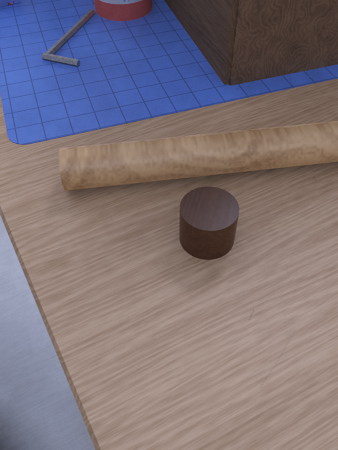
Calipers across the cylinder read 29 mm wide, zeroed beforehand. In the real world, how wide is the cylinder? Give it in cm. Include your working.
Actual size = 2.9 cm (from the question)
So the width is 2.9 cm.
